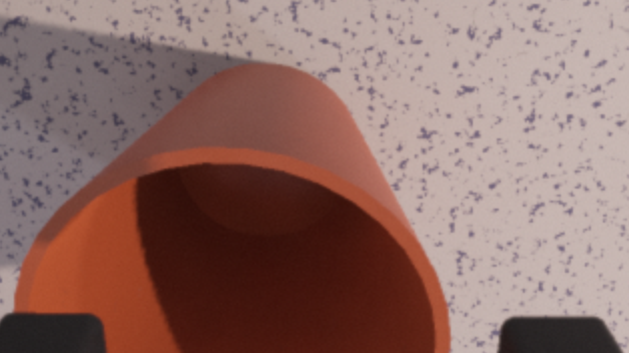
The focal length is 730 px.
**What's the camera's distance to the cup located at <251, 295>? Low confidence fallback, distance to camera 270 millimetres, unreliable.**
About 221 millimetres.

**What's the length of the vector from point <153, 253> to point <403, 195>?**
About 84 millimetres.

